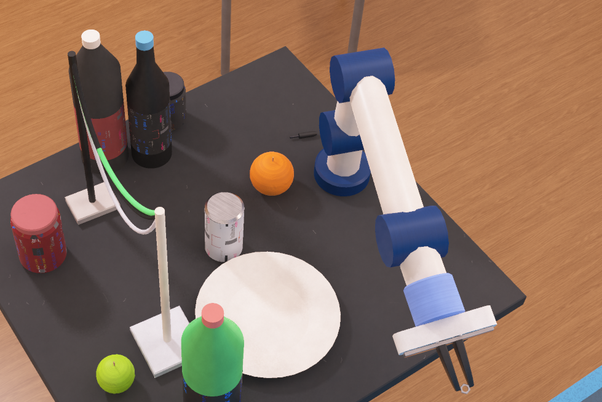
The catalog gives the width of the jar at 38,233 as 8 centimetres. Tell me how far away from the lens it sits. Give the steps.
Real size ~ 8.0 cm (from the question)
Endpoints: (14, 238), (62, 228)
Size in the image = sqrt((62 - 14)**2 + (238 - 228)**2) = 49 px
Focal length ~ 1060 px
Distance = focal length * real size / size in the image = 1060 * 8.0 / 49 = 173.1 cm
